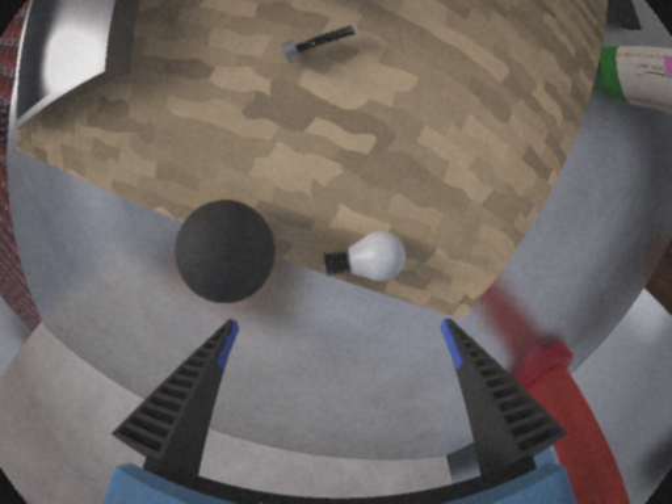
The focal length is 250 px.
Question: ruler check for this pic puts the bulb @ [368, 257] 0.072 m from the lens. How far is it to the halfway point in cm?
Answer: 3.6cm

